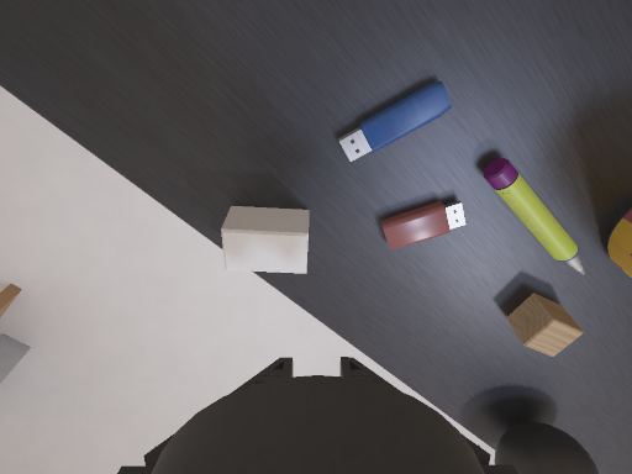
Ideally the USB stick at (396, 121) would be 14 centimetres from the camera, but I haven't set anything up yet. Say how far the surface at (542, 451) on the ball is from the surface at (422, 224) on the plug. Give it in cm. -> The distance is about 20.5 centimetres.
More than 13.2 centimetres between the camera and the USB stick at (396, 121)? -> yes
